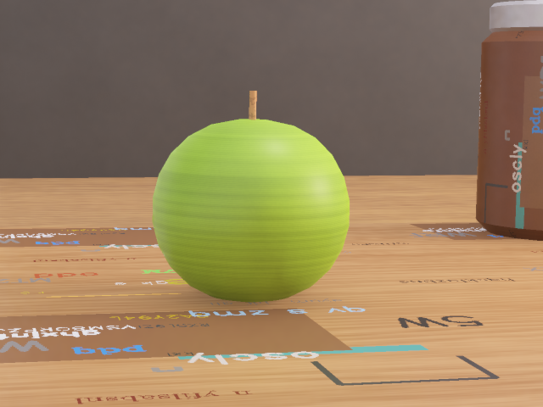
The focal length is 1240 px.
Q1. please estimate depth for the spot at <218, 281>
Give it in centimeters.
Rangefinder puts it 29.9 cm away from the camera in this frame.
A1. 29.9 cm

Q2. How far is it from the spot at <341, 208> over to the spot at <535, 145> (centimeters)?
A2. 15.3 cm

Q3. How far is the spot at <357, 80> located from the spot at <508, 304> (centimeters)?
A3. 42.7 cm

